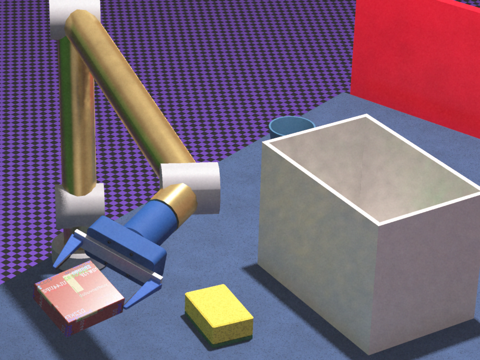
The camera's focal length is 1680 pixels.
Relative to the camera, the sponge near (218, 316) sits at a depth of 2.48 meters.
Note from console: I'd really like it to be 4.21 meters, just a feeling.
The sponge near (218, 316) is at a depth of 2.48 meters.
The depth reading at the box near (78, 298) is 2.06 meters.
